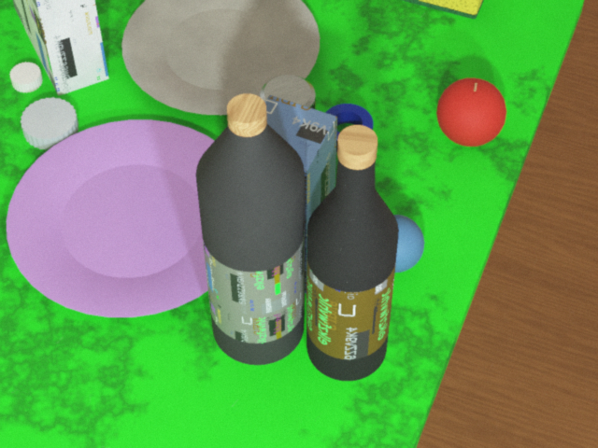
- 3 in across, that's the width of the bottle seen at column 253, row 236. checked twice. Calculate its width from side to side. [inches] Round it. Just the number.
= 3
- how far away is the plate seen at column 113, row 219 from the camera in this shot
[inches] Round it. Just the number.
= 45
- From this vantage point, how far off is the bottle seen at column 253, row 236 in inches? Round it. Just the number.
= 36
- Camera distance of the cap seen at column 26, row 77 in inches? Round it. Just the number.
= 49
